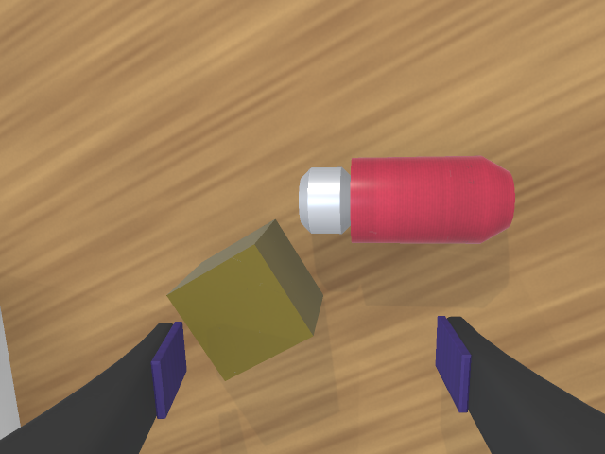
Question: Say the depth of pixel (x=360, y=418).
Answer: Approx. 166 millimeters

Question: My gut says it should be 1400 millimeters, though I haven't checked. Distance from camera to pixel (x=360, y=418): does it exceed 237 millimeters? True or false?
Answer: False

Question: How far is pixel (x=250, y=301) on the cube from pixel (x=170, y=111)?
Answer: Approx. 64 millimeters

